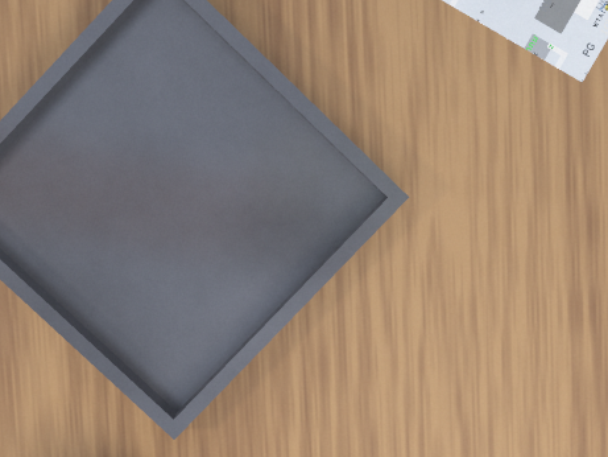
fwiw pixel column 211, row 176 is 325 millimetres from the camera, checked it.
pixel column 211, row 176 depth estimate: 325 millimetres
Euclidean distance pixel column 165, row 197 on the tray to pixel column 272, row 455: 148 millimetres
